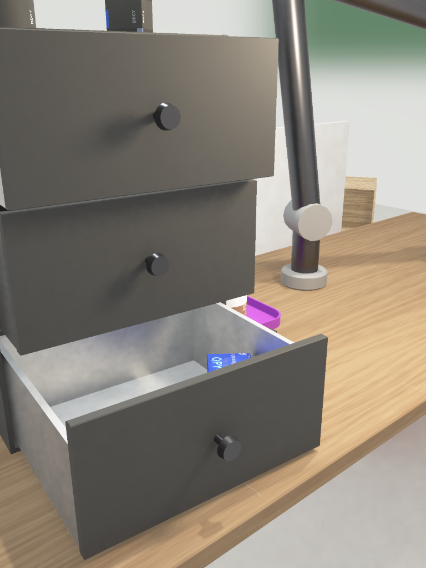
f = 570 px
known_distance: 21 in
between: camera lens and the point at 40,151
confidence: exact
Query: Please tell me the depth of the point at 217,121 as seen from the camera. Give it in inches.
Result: 25
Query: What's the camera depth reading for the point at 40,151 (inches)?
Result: 21
